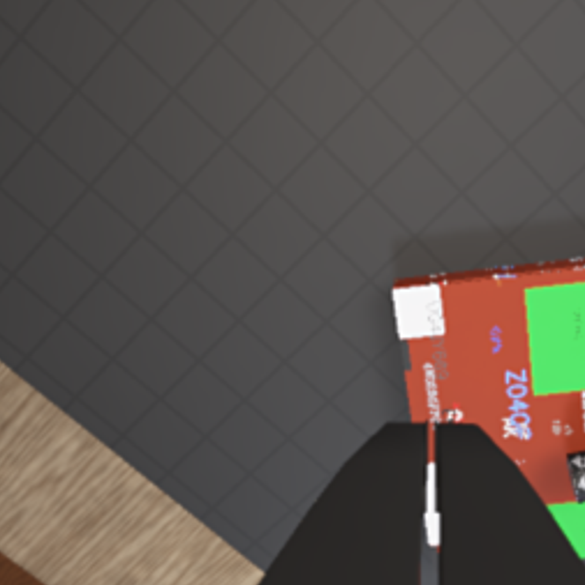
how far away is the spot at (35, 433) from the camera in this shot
Approximately 149.1 centimeters
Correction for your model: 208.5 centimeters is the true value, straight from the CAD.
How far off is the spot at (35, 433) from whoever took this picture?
208.5 centimeters
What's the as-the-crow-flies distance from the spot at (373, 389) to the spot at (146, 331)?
Approximately 14.1 centimeters
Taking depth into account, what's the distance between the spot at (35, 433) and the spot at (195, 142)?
Approximately 186.8 centimeters
